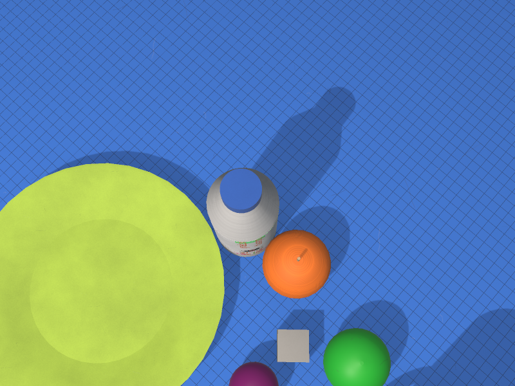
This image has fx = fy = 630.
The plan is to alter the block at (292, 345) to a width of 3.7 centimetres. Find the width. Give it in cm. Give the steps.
Distance from the camera ≈ 53.7 cm
Edge pixels: (277, 345), (308, 345)
Span in the image = 308 − 277 = 31 px
Real span = distance from the camera × span in the image ÷ focal length = 53.7 × 31 ÷ 630 = 2.6 cm
